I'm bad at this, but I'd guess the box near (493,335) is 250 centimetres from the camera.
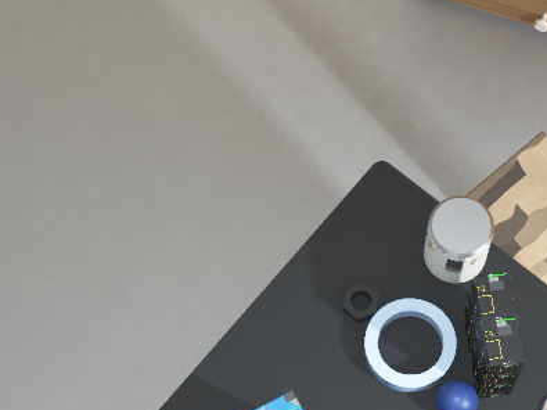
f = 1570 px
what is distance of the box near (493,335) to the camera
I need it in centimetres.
166
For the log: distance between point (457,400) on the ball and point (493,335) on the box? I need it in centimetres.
13
